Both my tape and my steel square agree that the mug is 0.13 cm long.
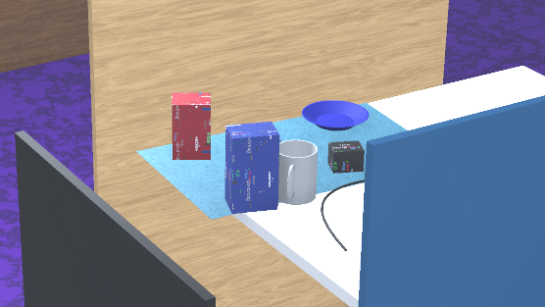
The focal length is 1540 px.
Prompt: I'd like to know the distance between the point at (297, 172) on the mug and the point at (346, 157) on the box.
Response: My estimate is 0.19 m.

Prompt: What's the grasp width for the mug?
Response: Roughly 0.07 m.

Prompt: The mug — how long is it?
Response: I think there's been a mix-up: it looks like 0.13 m, not 0.13 cm.

